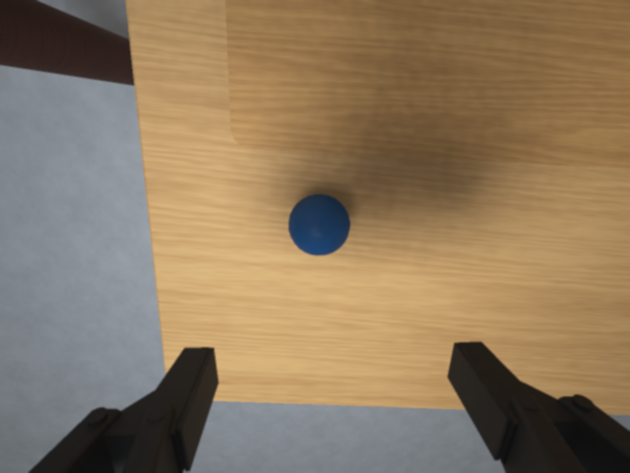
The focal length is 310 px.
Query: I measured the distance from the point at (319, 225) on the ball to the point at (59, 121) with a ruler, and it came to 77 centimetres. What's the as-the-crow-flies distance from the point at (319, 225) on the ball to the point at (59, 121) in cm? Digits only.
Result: 77
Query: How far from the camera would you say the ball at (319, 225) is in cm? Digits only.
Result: 16.6
